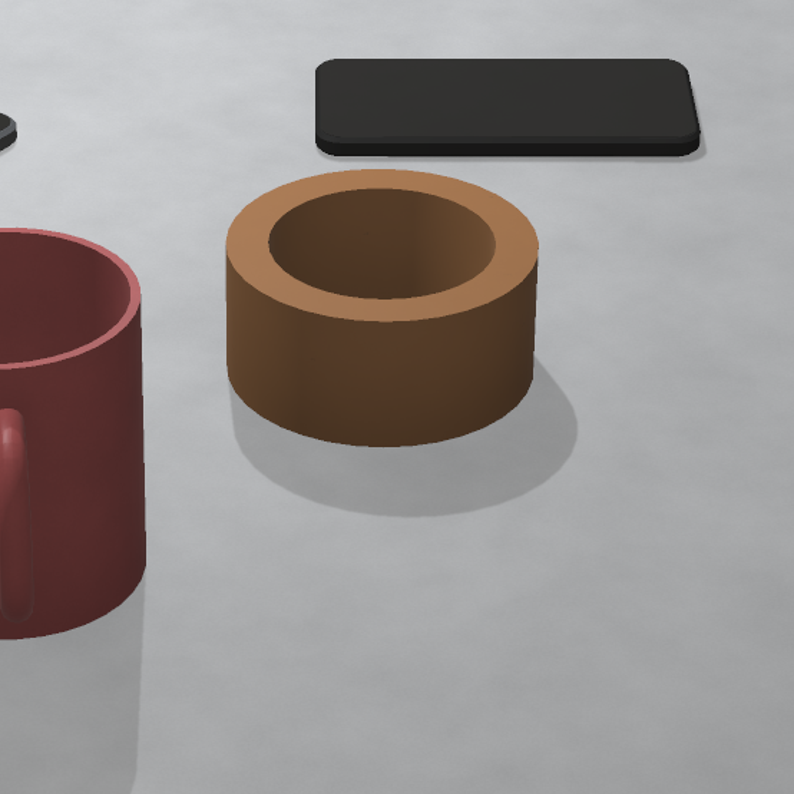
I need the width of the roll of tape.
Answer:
About 10.2 cm.
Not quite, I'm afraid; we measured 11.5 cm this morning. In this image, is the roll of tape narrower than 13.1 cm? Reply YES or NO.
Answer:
YES
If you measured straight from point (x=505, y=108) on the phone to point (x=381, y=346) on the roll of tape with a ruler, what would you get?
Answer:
Straight line: 26.7 cm.
